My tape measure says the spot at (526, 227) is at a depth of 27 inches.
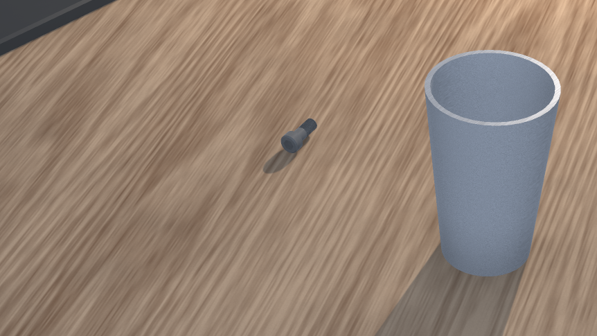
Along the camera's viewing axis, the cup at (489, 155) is 26 inches out.
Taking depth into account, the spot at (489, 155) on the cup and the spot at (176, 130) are 8 inches apart.
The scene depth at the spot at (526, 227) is 27 inches.
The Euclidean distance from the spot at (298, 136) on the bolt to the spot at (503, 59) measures 5 inches.
